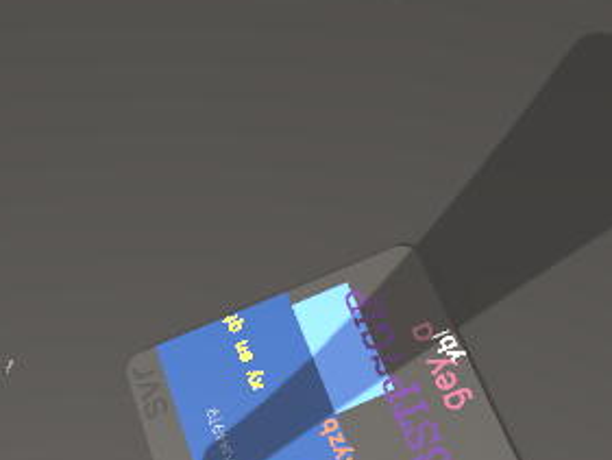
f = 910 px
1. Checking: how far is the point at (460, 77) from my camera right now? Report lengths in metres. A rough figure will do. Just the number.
0.18
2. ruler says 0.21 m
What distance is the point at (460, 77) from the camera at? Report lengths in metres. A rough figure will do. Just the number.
0.21
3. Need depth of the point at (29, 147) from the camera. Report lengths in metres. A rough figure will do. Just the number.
0.22
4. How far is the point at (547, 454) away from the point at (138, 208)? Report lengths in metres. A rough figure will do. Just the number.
0.1
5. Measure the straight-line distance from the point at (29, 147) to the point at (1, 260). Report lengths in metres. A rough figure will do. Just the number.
0.03
